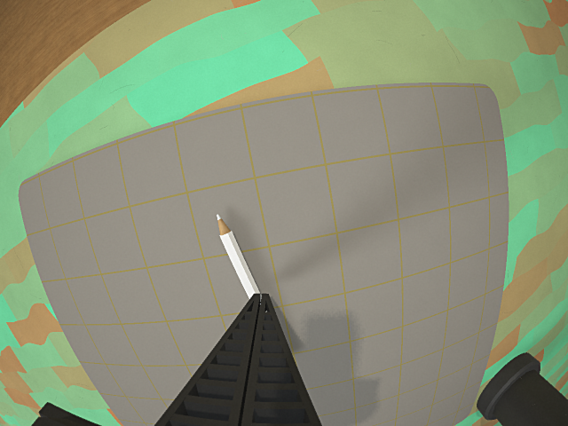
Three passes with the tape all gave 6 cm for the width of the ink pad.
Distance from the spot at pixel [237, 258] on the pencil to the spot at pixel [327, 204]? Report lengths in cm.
5.7 cm
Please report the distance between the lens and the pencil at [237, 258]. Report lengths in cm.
14.2 cm
